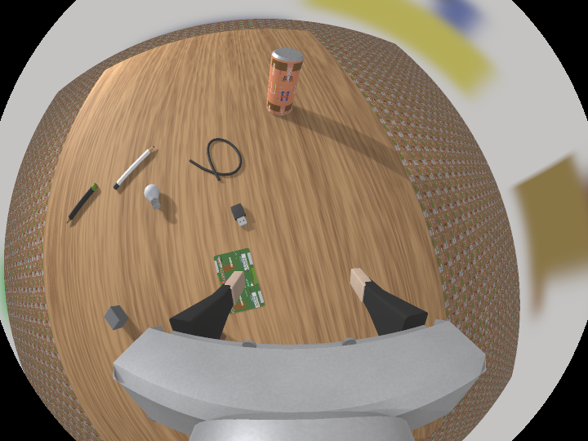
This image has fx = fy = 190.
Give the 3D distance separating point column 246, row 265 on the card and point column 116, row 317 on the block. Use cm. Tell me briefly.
Around 23.3 centimeters, point to point.
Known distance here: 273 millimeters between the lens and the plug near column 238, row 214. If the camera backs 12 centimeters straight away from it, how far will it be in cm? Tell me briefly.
Going by the figure you gave, it's 39.3 centimeters.
